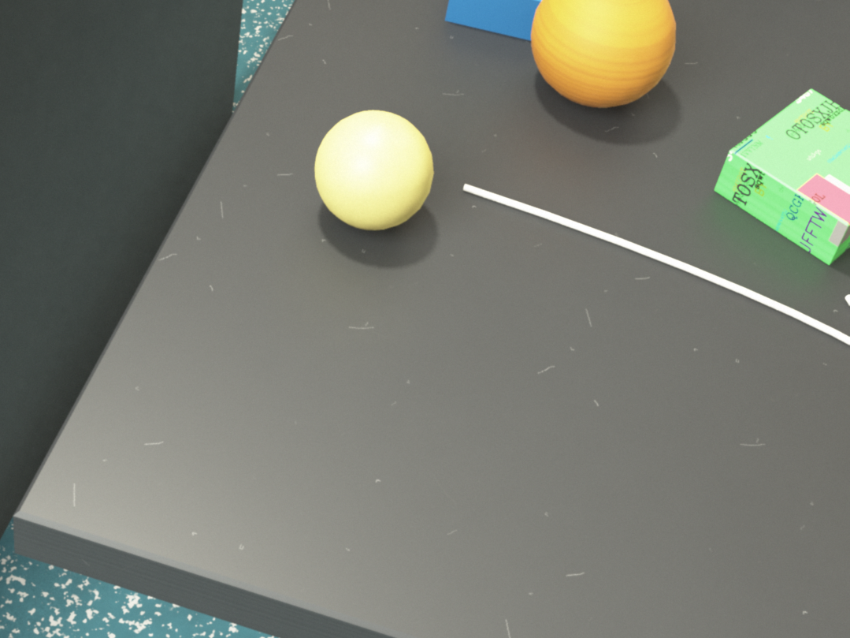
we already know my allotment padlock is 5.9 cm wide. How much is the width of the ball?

5.5 cm

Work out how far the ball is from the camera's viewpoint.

74.5 cm

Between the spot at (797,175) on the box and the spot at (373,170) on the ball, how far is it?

22.4 cm

